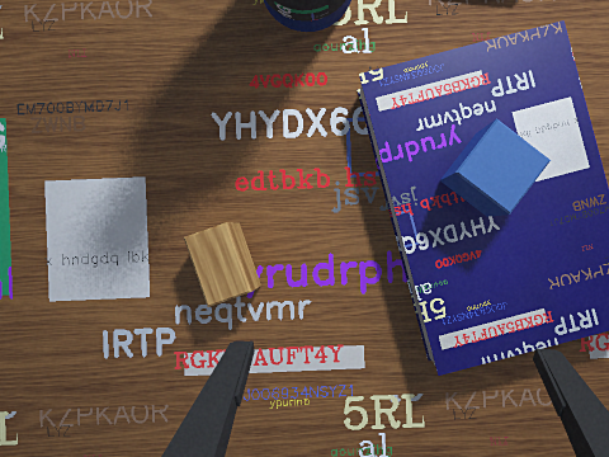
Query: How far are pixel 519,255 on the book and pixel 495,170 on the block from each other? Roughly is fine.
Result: 6 cm
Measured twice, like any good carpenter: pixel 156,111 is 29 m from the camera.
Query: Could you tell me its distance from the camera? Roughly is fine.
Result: It looks closer to 29 cm, so I'd double-check that 29 m.
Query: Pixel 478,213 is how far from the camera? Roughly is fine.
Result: 24 cm
